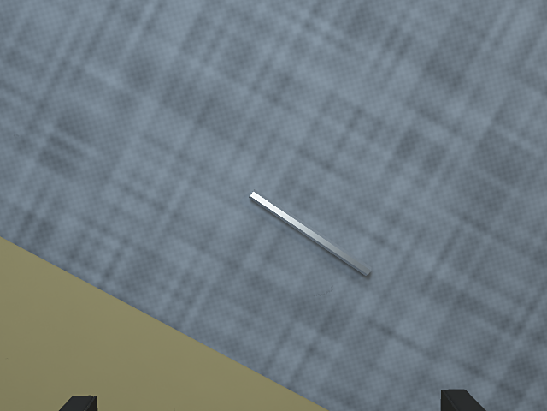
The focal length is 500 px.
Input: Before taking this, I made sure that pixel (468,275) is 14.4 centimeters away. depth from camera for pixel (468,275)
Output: The stated value is 14.4 centimeters.
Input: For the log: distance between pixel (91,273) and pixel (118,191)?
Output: It comes to 2.4 centimeters.
